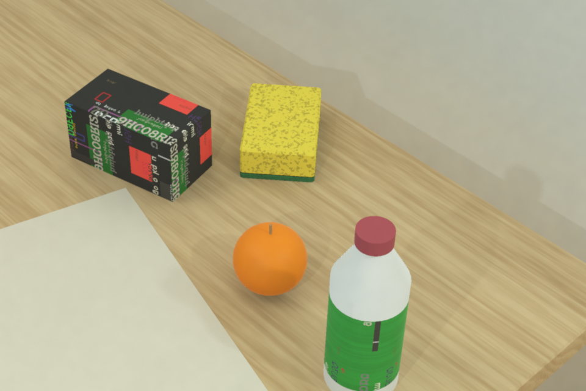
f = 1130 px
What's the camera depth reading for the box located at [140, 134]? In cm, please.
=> 105.7 cm
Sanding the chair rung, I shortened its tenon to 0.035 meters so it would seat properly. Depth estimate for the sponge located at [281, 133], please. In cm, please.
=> 111.7 cm
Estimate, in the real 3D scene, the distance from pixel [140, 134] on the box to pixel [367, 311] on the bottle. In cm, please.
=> 32.7 cm
